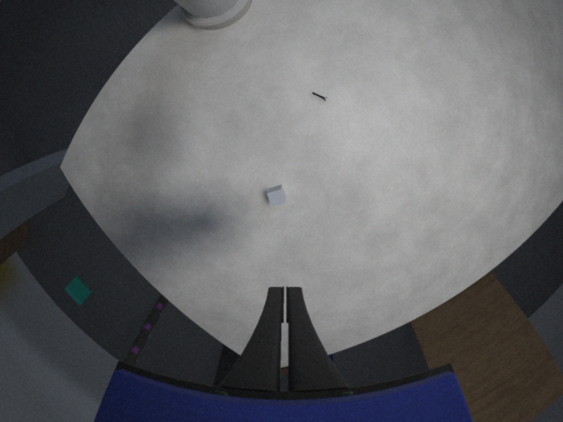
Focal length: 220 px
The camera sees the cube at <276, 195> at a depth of 27.6 centimeters.
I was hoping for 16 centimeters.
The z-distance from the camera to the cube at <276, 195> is 27.6 centimeters.
